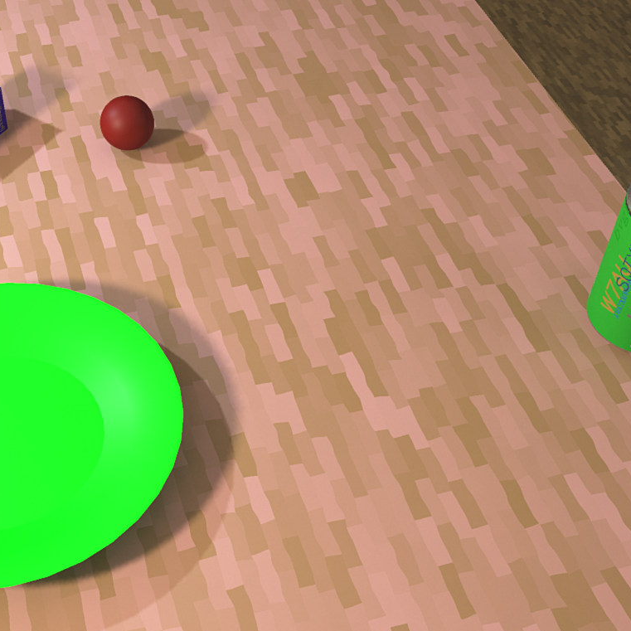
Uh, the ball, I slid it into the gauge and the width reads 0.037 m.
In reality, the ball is 0.037 m wide.
